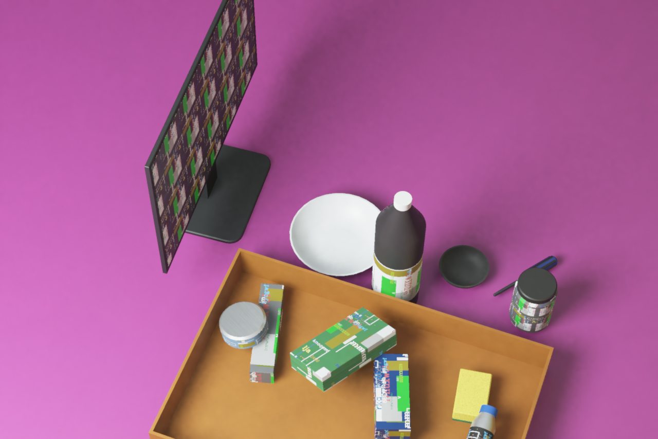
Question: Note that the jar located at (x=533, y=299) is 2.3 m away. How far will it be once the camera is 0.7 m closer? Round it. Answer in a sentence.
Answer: It works out to 1.6 m.

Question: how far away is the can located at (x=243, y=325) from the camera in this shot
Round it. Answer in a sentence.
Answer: It's 2.3 m away.

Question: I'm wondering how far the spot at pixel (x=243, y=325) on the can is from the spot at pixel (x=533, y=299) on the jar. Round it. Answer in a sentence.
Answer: It comes to 0.5 m.

